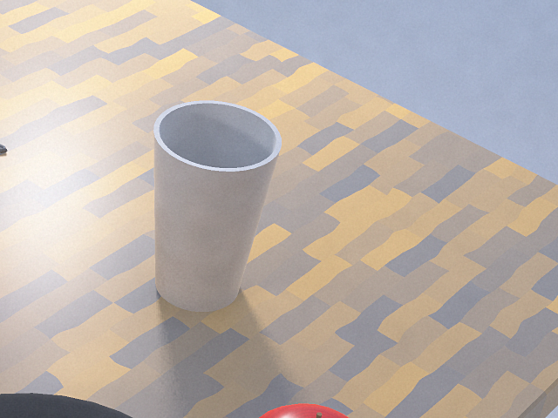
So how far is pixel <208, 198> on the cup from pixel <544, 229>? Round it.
Roughly 28 centimeters
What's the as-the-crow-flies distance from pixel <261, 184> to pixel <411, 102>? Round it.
Roughly 170 centimeters
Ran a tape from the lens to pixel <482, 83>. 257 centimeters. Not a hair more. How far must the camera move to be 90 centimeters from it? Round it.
167 centimeters
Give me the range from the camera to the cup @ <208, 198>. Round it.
Roughly 80 centimeters
